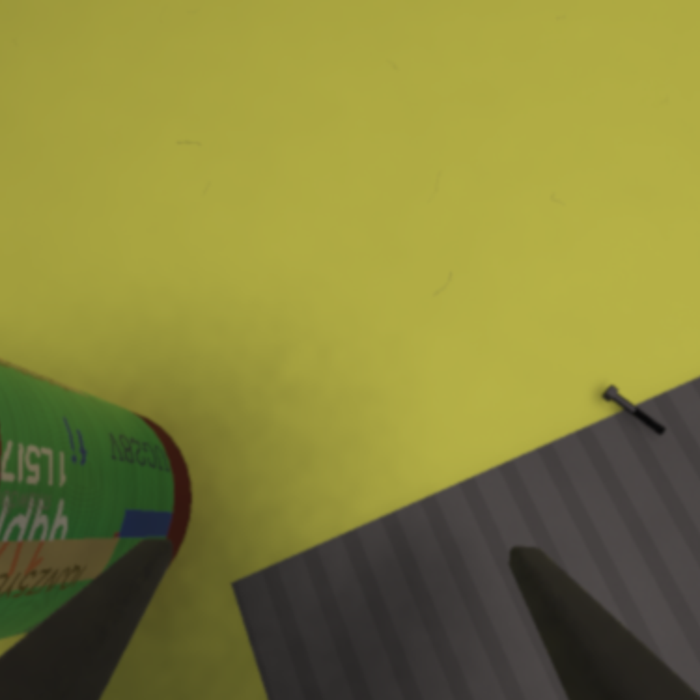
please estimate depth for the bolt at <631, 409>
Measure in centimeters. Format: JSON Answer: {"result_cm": 18.1}
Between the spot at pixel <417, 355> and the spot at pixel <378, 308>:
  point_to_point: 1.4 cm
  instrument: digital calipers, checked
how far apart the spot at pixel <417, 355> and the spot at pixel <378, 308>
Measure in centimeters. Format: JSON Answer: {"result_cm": 1.4}
